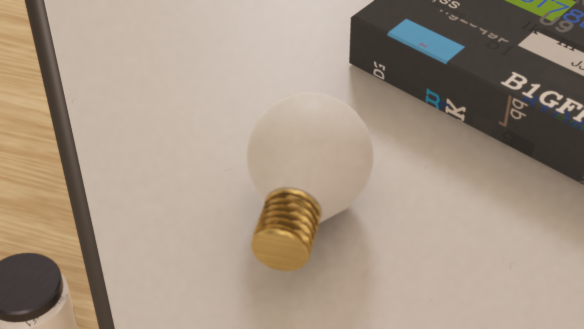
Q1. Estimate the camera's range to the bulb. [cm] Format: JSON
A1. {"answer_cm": 29}

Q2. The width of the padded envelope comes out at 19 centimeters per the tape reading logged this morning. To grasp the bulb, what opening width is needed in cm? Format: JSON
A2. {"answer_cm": 3}

